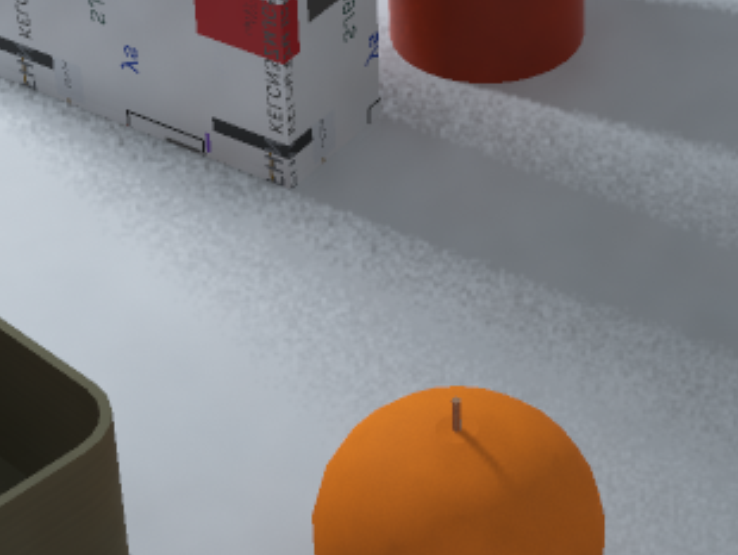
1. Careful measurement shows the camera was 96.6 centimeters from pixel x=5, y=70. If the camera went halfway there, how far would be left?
Going by the figure you gave, it's 48.3 centimeters.
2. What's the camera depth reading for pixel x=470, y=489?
The camera is 67.6 centimeters from pixel x=470, y=489.
